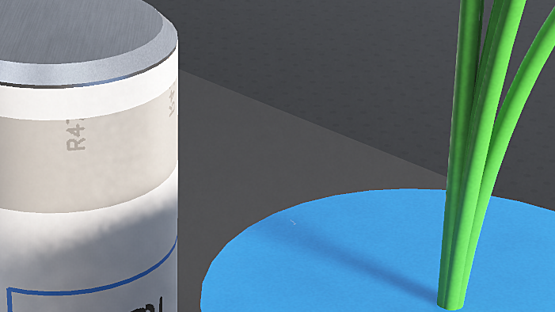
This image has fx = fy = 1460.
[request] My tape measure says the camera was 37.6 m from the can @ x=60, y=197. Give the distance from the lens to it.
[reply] I think there's been a mix-up: it looks like 37.6cm, not 37.6 m.
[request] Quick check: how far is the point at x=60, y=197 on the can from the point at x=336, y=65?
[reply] 254.5cm
